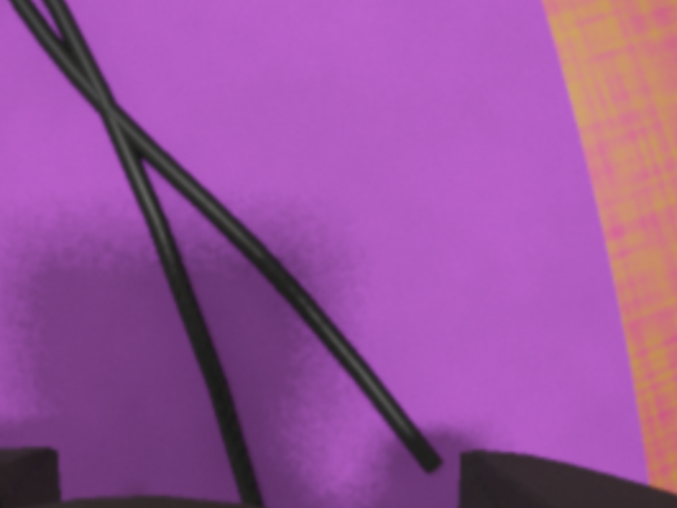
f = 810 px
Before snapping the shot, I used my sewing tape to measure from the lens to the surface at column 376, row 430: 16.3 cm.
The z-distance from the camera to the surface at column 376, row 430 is 16.3 cm.
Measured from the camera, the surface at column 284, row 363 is 16.3 cm away.
